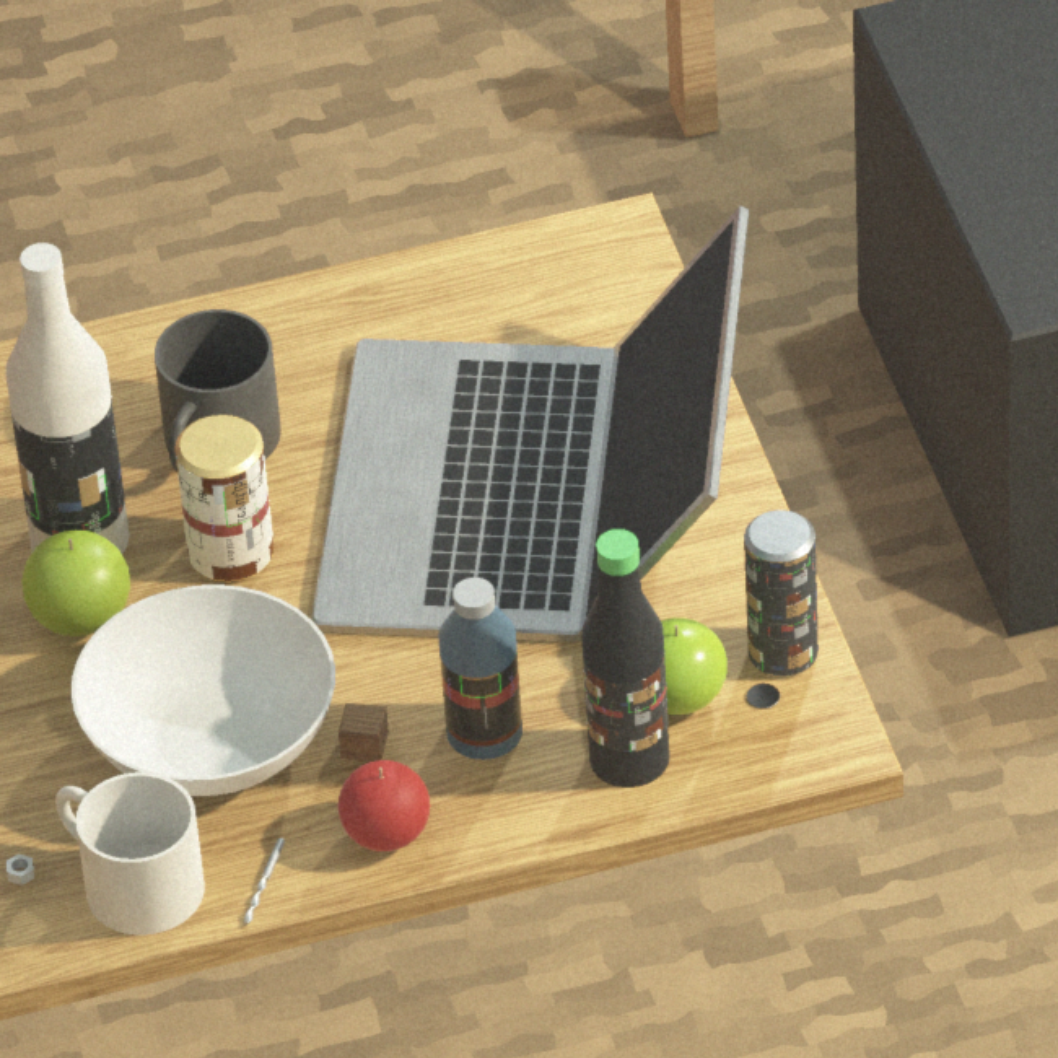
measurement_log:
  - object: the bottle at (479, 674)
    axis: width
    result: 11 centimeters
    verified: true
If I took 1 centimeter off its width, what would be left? 10 centimeters
